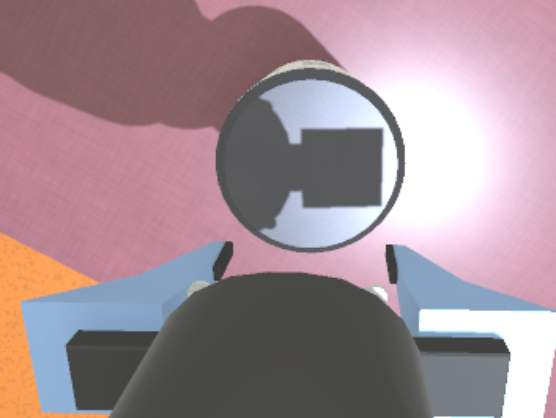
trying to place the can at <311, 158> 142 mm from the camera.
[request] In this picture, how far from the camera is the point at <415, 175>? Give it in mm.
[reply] 294
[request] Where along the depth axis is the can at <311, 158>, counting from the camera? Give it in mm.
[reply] 182
